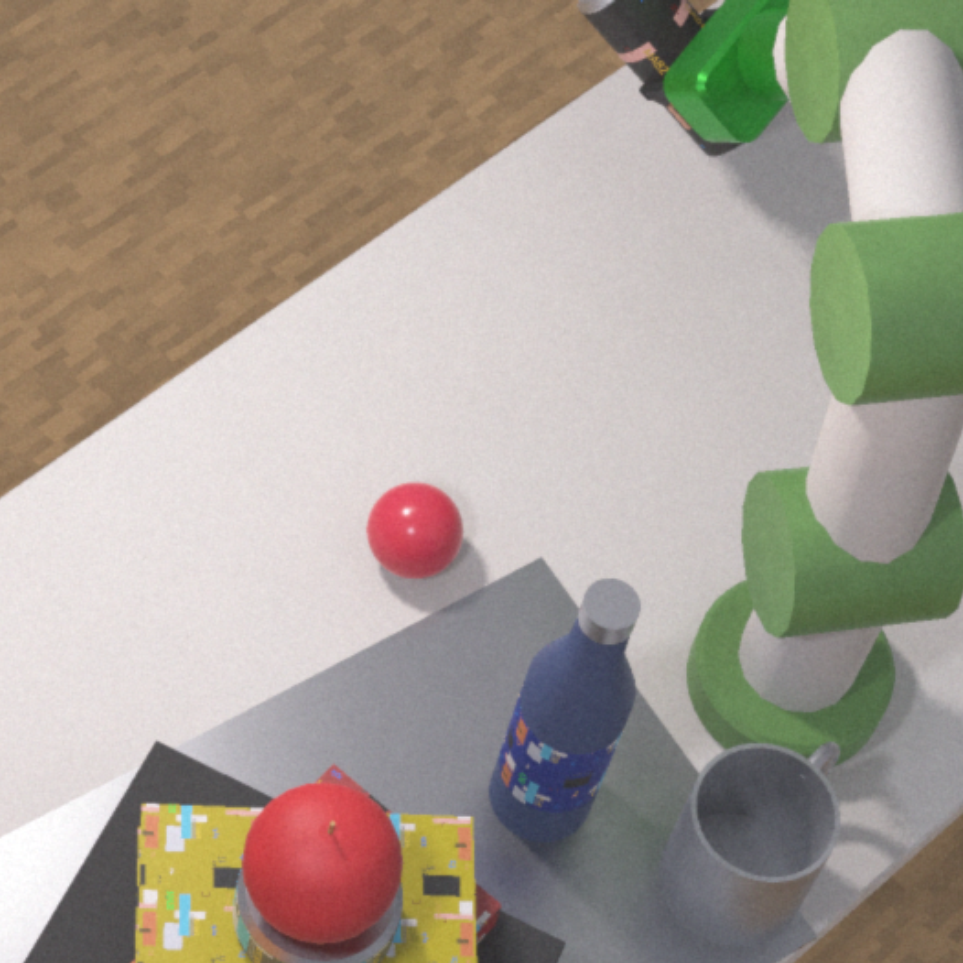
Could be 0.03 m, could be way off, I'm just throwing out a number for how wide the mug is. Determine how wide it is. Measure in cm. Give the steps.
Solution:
Depth: about 192.6 cm
Edges: (687, 799), (821, 867)
Size in the image = sqrt((821 - 687)^2 + (867 - 799)^2) = 150 px
Focal length: about 3390 px
Real size = depth * size in the image / focal length = 192.6 * 150 / 3390 = 8.5 cm
